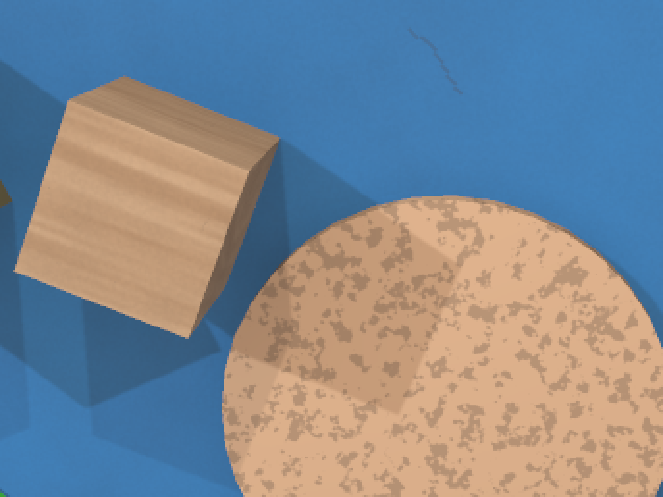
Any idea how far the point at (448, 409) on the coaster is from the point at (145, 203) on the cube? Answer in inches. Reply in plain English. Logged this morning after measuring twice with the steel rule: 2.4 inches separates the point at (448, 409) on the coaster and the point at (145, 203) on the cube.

The answer is 2.4 inches.

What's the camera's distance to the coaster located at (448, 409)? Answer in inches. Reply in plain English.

Depth: 7.6 inches.

